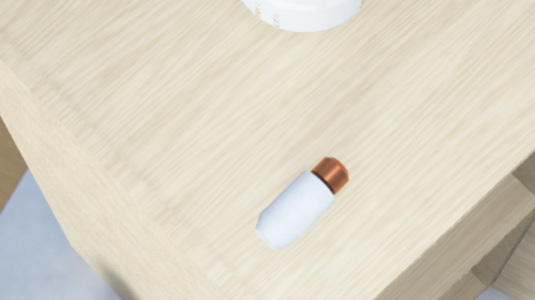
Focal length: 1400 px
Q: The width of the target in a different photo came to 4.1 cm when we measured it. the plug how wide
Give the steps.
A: Distance ≈ 64.1 cm
Endpoints: (288, 187), (318, 218)
Size in pixels = √((318 − 288)² + (218 − 187)²) = 43 px
Actual size = distance × size in pixels / focal length = 64.1 × 43 / 1400 = 2.0 cm
